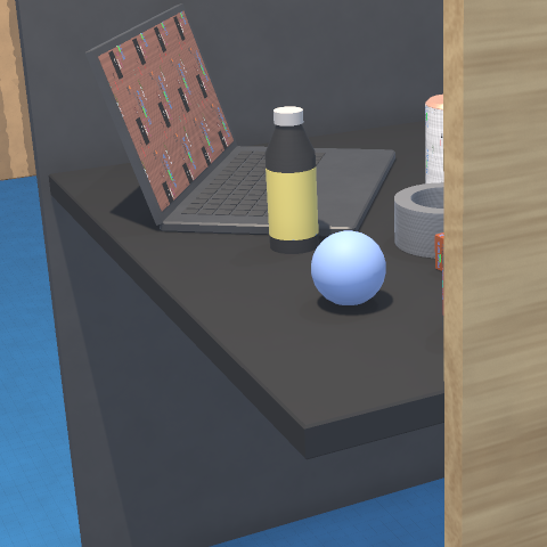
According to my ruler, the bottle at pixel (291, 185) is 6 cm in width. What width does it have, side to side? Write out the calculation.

Real size ≈ 6.0 cm (given)
There's nothing to calculate: the width is 6.0 cm.
